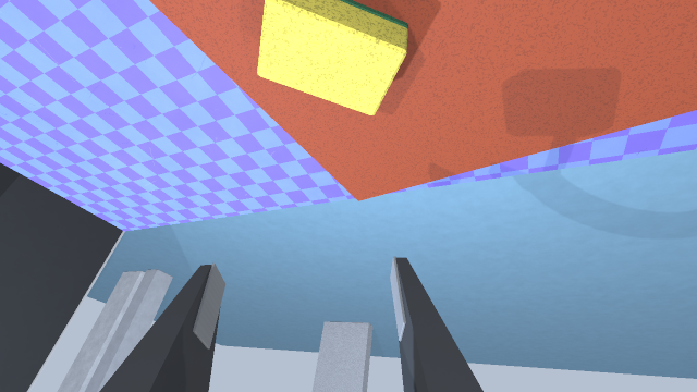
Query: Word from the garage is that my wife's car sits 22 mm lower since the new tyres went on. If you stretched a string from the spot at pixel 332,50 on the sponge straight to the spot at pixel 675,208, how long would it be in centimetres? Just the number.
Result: 161.7
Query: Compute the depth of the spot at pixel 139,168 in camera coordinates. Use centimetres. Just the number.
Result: 43.2
